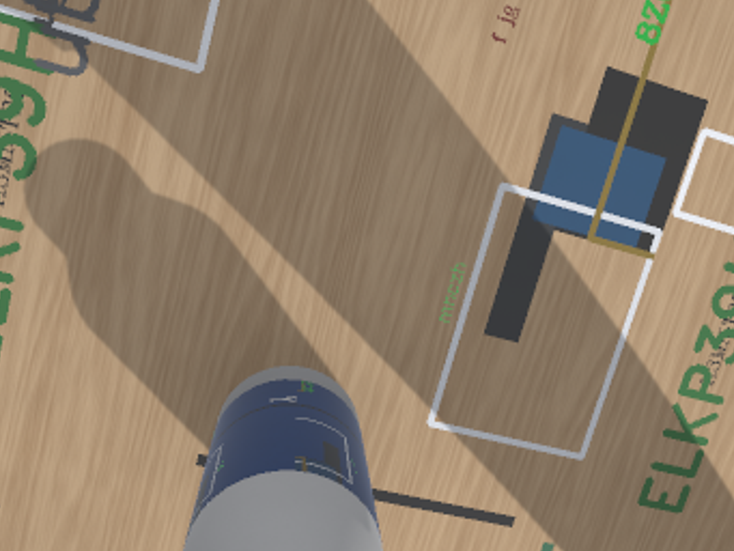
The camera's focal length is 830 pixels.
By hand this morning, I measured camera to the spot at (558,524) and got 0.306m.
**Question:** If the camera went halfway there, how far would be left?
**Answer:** 0.153m

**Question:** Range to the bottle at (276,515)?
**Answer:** 0.183m

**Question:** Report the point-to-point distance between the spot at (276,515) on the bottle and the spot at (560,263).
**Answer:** 0.147m

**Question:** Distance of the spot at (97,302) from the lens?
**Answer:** 0.278m

